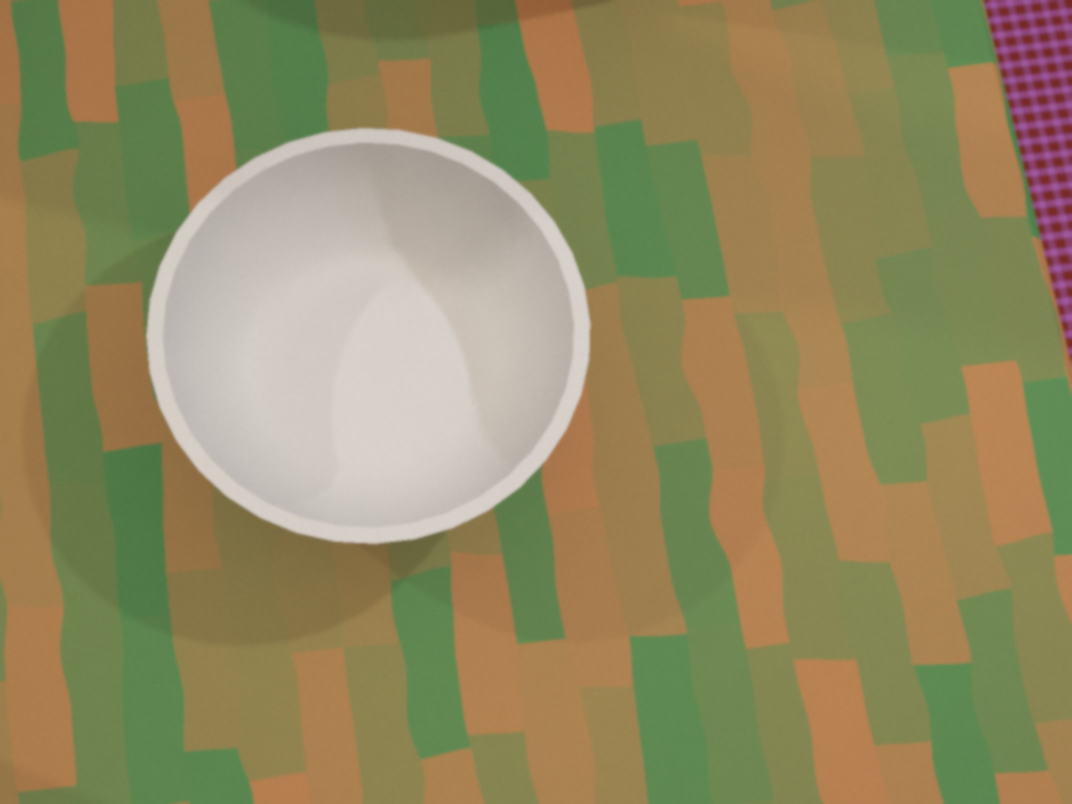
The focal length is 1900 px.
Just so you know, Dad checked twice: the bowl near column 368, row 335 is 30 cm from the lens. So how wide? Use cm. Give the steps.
Depth = 30.0 cm (your figure)
Edges: (150, 360), (587, 311)
Size in pixels = sqrt((587 - 150)**2 + (360 - 311)**2) = 440 px
Physical size = depth * size in pixels / focal length = 30.0 * 440 / 1900 = 6.9 cm
